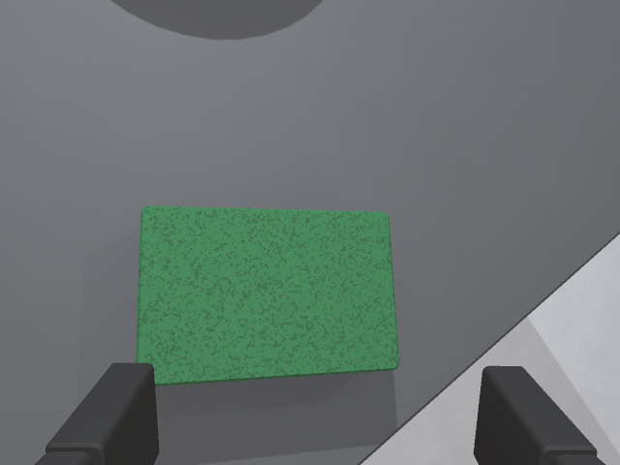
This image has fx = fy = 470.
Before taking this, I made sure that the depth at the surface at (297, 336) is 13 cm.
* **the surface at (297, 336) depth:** 13 cm
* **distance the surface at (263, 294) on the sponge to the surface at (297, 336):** 1.5 cm
